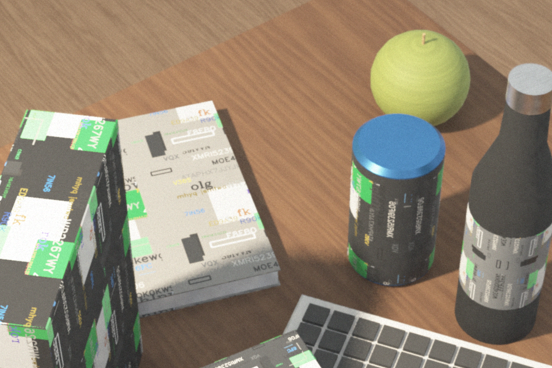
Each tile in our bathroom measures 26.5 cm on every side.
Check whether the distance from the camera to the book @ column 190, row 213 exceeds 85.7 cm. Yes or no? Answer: Yes
